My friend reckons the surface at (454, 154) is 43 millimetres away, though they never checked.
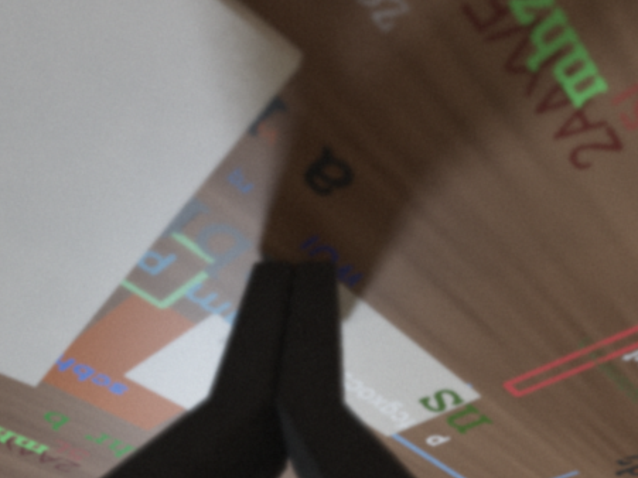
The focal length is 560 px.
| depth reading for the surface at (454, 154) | 84 millimetres |
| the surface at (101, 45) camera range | 74 millimetres |
